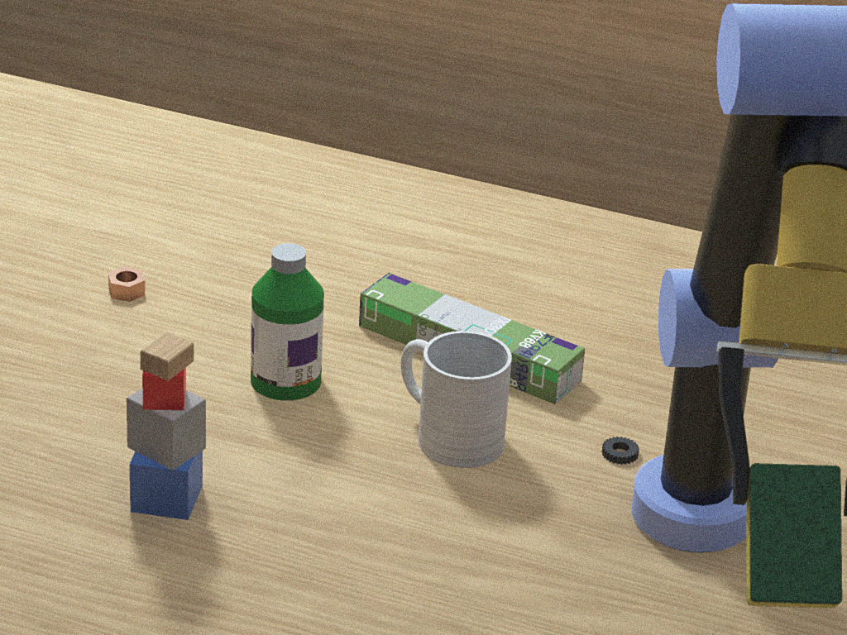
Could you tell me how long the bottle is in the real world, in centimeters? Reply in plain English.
The span of the bottle along its longest direction is 14 cm.
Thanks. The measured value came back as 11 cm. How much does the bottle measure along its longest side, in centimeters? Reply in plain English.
The overall length of the bottle works out to 11 cm.
